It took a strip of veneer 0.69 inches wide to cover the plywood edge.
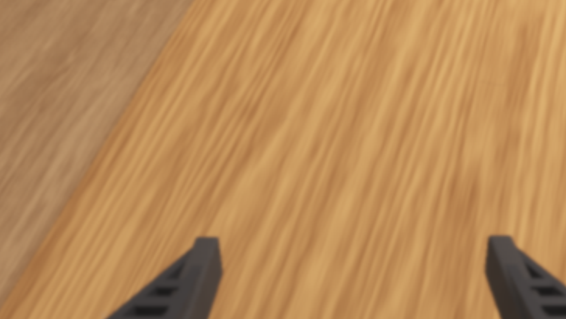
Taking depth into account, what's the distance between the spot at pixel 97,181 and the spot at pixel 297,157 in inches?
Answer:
3.4 inches
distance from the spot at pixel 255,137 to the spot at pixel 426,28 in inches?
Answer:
3.9 inches
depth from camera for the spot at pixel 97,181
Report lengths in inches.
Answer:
9.6 inches
